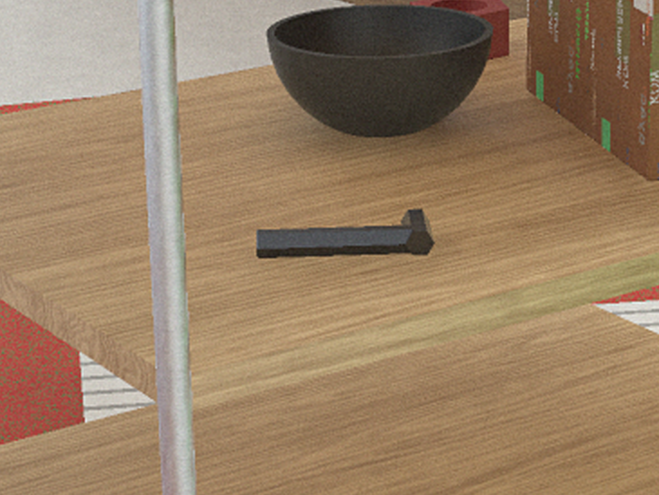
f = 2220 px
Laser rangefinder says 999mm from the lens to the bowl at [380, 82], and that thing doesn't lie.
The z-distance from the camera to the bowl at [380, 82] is 999mm.
